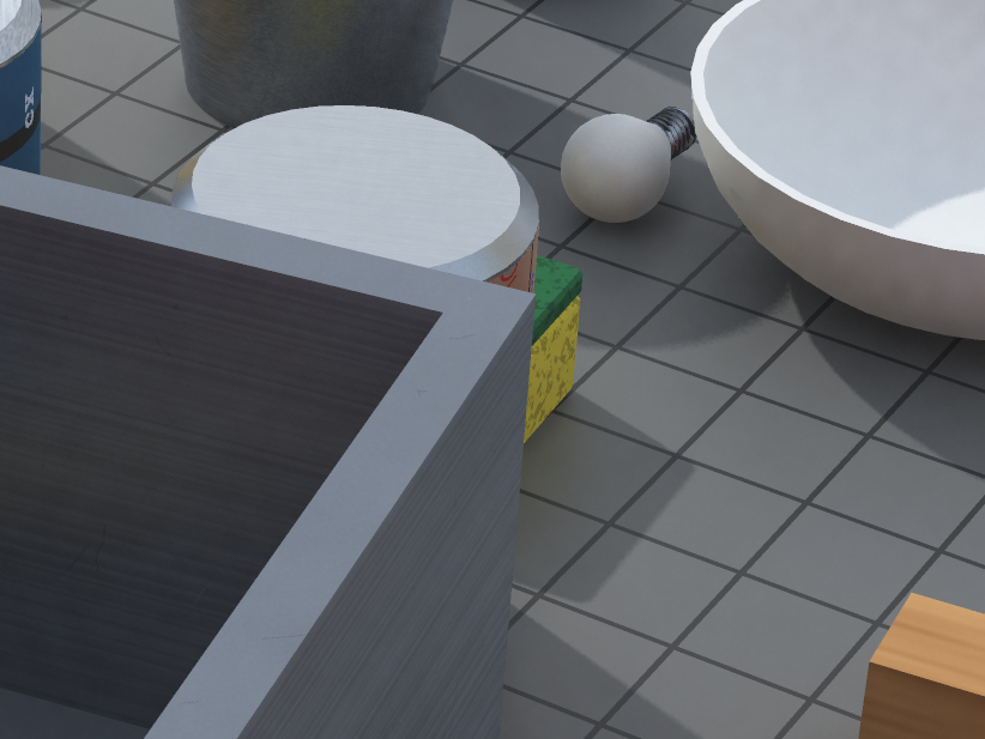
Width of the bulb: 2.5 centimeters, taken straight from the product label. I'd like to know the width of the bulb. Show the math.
True size = 2.5 cm, as given
No estimate is needed, so the answer is 2.5 cm.
